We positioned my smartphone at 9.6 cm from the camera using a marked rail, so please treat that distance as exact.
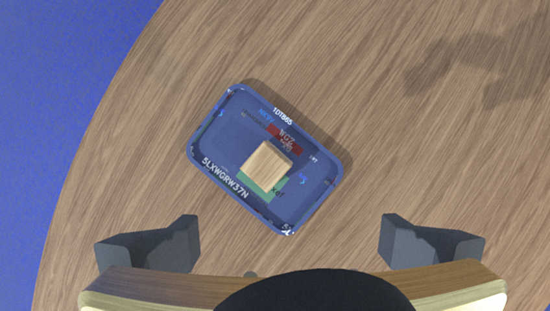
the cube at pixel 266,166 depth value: 25.2 cm
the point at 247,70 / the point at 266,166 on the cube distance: 10.6 cm
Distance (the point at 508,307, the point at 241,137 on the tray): 45.1 cm
